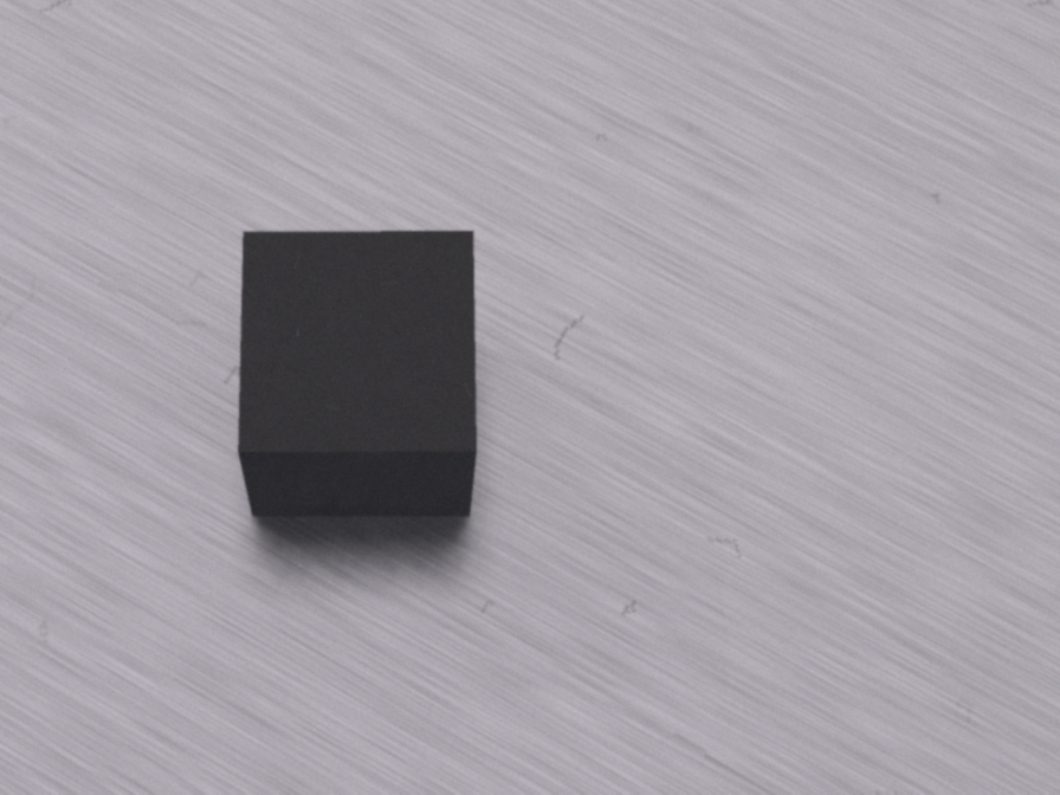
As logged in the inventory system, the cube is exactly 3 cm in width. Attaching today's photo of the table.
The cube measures 3 cm across.
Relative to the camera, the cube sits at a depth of 30 cm.
